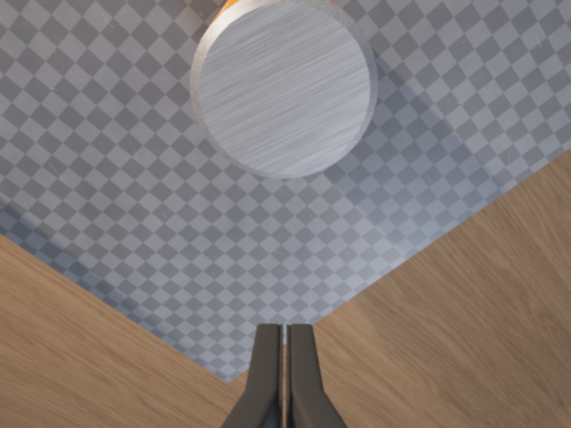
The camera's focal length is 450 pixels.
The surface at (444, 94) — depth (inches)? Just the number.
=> 11.4
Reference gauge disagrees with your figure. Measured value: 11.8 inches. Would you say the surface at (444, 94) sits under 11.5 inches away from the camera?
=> no
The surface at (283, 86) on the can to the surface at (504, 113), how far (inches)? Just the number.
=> 7.8
